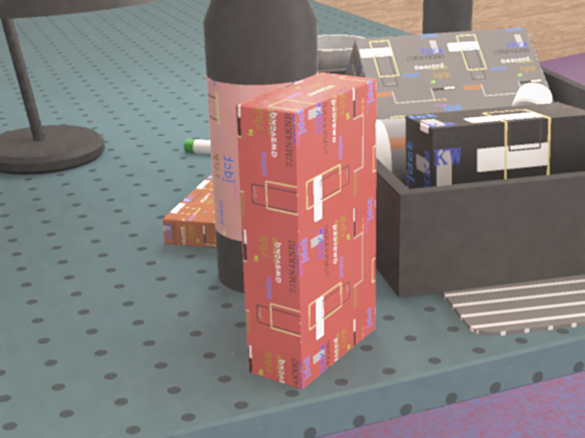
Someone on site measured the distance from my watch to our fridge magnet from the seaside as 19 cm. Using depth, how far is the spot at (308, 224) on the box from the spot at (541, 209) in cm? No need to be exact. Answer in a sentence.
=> The segment joining the spot at (308, 224) on the box and the spot at (541, 209) has a length of 21 cm.
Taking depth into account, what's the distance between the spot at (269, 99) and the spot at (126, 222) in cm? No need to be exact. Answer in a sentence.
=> A string stretched from the spot at (269, 99) to the spot at (126, 222) would measure 32 cm.
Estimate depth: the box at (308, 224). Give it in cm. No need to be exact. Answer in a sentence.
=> The range from the camera to the box at (308, 224) is 52 cm.
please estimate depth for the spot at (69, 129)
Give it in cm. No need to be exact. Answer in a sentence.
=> The distance from the camera to the spot at (69, 129) is 102 cm.
